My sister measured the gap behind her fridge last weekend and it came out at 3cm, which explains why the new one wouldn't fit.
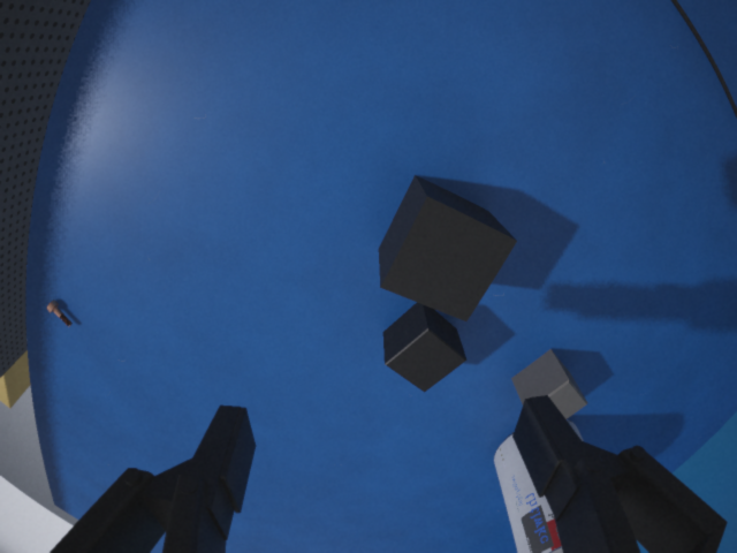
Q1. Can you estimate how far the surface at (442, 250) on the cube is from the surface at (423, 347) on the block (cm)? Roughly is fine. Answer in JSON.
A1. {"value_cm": 6}

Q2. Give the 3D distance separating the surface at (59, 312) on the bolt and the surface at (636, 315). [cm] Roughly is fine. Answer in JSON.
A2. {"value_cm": 41}

